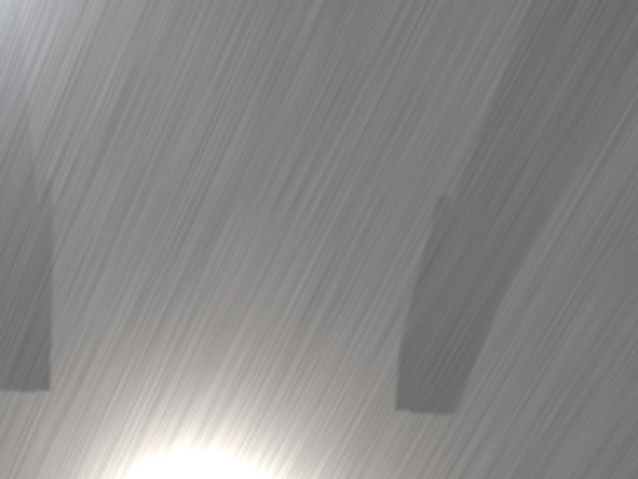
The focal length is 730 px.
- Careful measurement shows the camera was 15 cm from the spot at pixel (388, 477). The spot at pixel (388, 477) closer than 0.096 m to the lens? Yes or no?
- no
